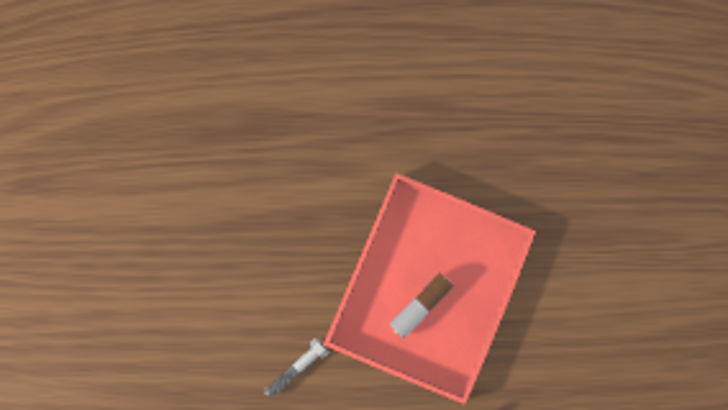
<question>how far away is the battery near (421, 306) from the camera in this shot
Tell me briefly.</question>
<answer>Around 414 millimetres.</answer>
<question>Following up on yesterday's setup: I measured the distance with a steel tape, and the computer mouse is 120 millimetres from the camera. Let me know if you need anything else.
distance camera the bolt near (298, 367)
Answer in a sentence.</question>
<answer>That's 417 millimetres.</answer>
